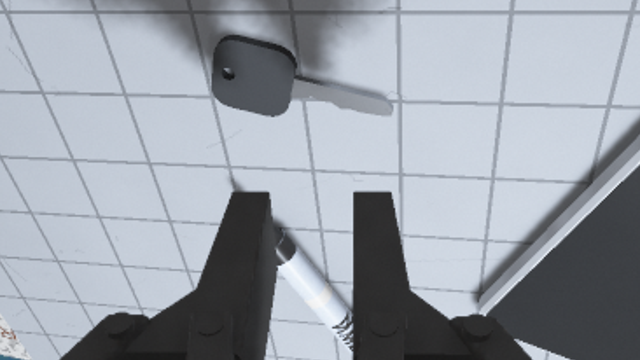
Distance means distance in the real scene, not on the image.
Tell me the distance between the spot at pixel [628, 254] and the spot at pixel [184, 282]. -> Approx. 0.16 metres.
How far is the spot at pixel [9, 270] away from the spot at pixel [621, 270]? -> Approx. 0.24 metres.
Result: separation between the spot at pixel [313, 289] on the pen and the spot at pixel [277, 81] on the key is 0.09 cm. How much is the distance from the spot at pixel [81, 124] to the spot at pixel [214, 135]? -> Approx. 0.05 metres.
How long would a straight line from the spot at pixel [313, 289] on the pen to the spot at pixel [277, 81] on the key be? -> About 0.09 metres, going by the photo. Is 0.09 cm a typo?
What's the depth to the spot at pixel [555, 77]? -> Approx. 0.16 metres.
